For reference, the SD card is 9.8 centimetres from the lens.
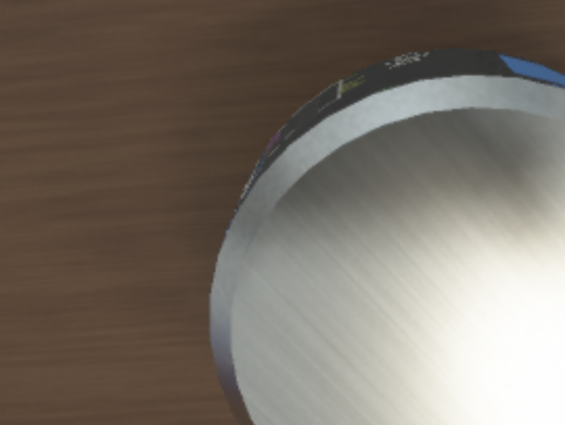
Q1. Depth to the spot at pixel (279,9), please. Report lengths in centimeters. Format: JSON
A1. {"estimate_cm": 16.8}

